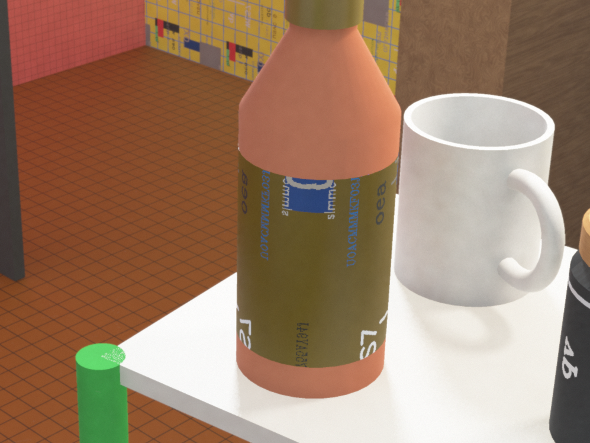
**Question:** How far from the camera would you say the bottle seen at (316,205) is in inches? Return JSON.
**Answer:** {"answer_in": 20.8}

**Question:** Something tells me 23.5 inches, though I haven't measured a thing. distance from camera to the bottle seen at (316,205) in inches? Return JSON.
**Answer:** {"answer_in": 20.8}

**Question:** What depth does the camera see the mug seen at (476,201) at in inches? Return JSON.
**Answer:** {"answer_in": 24.2}

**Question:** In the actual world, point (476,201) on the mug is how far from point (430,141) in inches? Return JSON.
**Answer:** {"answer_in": 1.3}

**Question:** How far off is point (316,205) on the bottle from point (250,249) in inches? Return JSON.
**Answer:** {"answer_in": 1.5}

